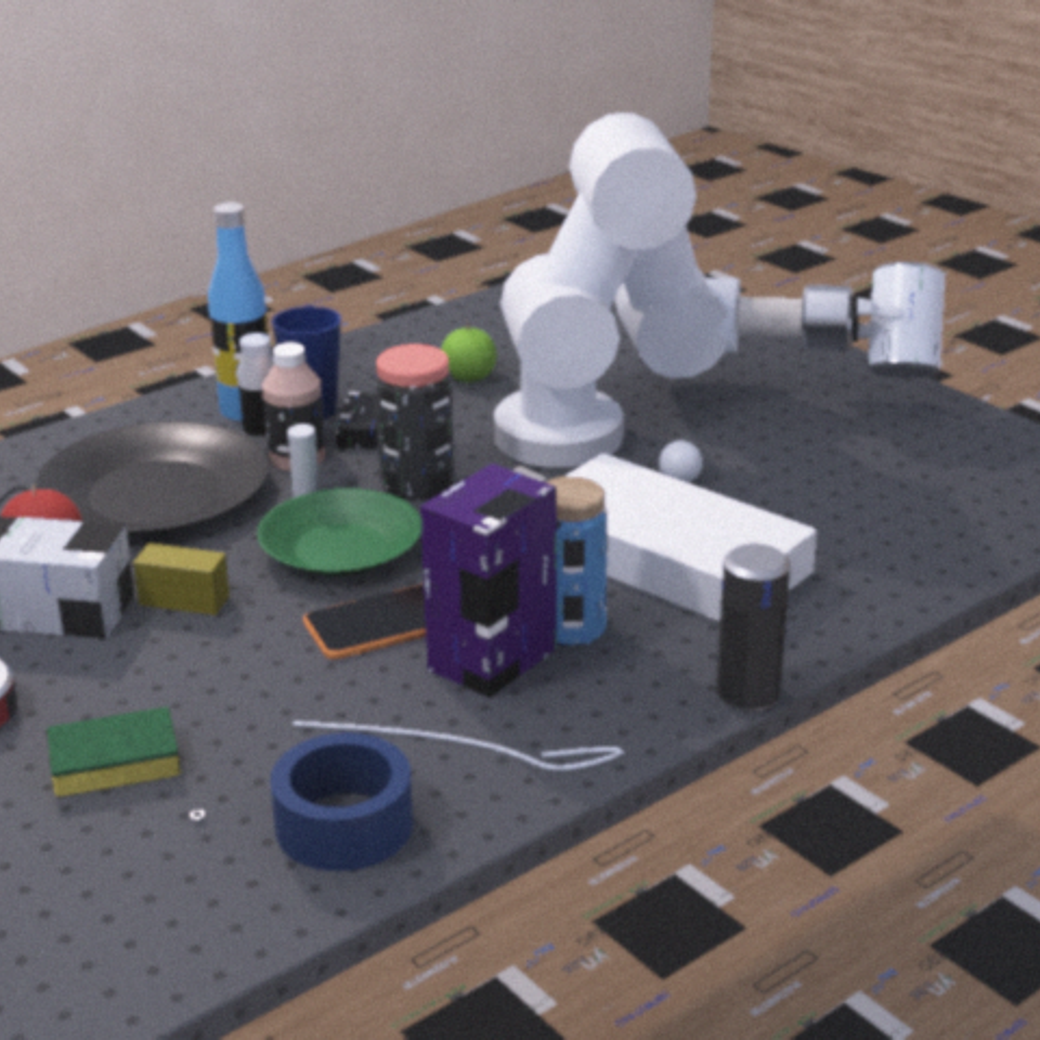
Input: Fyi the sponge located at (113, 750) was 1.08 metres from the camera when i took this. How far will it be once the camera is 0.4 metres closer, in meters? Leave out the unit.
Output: 0.68
